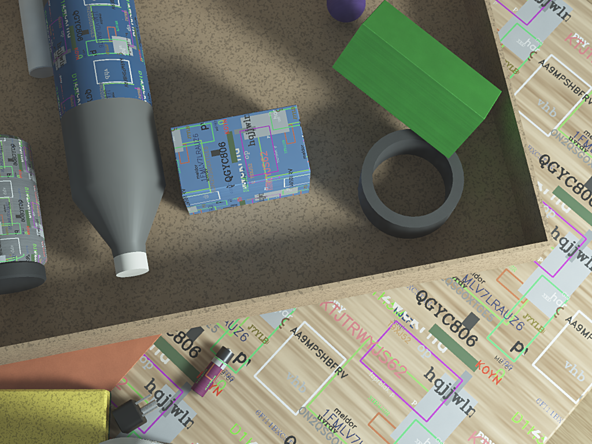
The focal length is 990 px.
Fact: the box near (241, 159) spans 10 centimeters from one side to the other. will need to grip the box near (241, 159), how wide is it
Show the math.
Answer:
True size ≈ 10.0 cm, as given
So the width is 10.0 cm.
